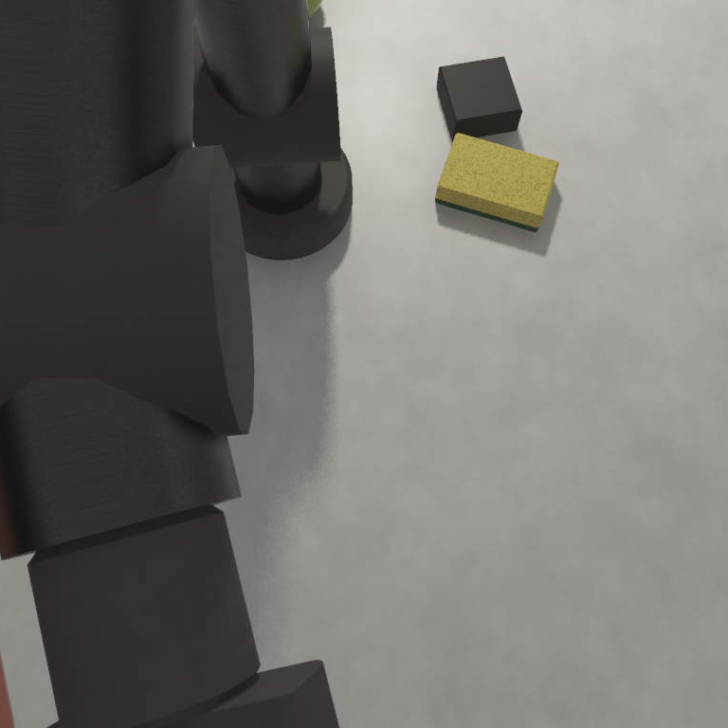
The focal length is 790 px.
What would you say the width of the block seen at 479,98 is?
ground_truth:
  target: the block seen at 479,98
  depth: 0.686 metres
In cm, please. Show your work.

Distance ≈ 68.6 cm (given)
Endpoints: (441, 105), (516, 92)
Apparent size = √((516 − 441)² + (105 − 92)²) = 76 px
Physical size = distance × apparent size ÷ focal length = 68.6 × 76 ÷ 790 = 6.6 cm
